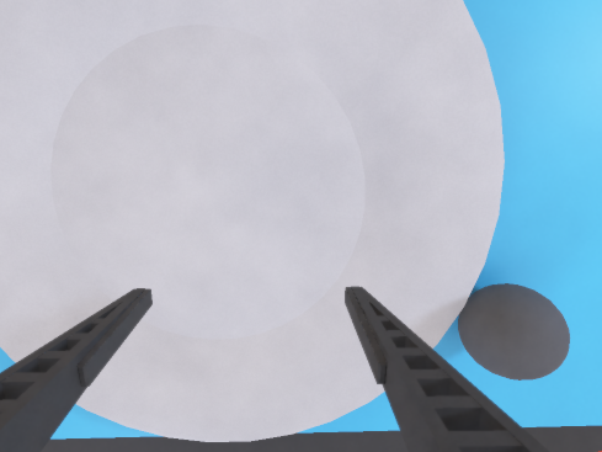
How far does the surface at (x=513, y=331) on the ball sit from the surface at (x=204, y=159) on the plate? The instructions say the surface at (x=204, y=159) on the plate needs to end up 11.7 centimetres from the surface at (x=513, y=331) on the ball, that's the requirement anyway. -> approx 15.3 centimetres
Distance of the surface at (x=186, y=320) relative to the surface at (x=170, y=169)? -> 8 centimetres or so.
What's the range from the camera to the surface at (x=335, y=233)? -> 16.7 centimetres or so.
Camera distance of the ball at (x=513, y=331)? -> Depth: 14.4 centimetres.
